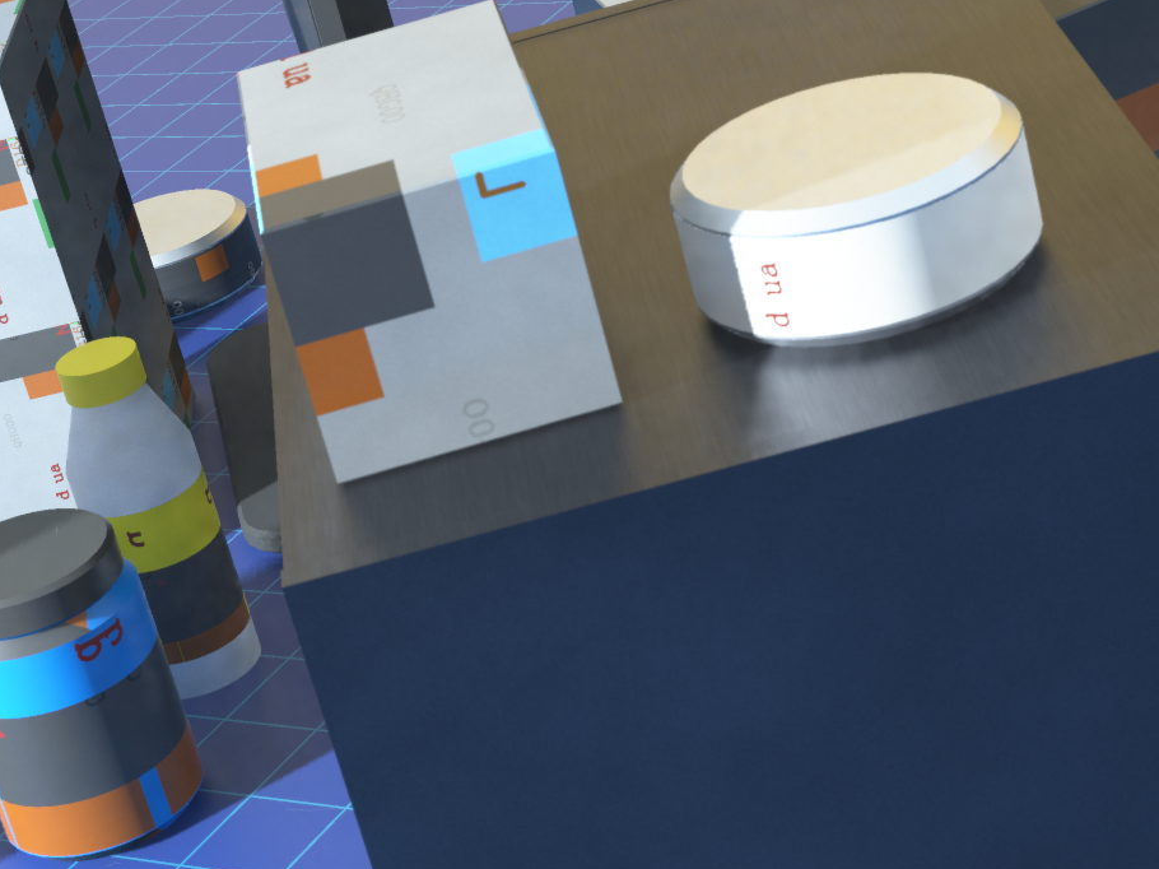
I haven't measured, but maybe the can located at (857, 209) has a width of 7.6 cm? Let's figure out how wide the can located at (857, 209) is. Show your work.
Depth ≈ 81.8 cm
Endpoints: (684, 253), (1030, 167)
Span in pixels = √((1030 − 684)² + (253 − 167)²) = 357 px
Focal length ≈ 3490 px
Physical span = depth × span in pixels ÷ focal length = 81.8 × 357 ÷ 3490 = 8.4 cm
